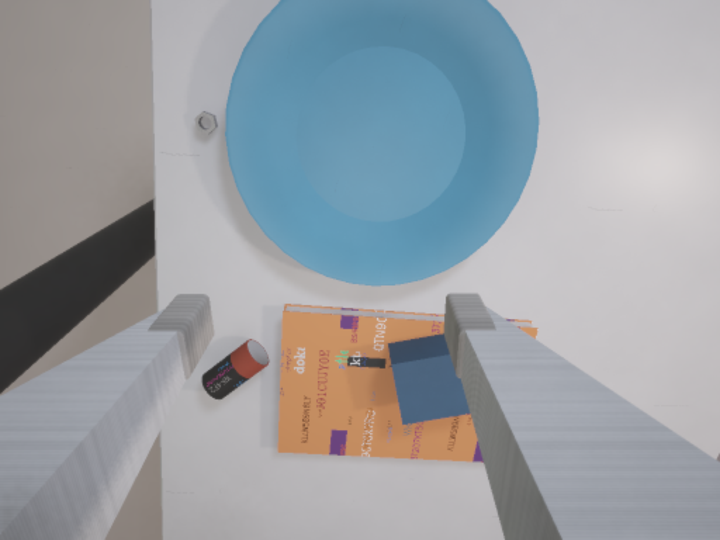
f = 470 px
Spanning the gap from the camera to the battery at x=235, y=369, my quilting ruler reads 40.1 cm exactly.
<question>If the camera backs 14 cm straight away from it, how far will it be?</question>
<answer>54.1 cm.</answer>
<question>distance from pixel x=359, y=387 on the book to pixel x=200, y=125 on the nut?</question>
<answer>25.6 cm.</answer>
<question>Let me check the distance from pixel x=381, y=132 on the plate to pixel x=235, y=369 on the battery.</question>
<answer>22.9 cm.</answer>
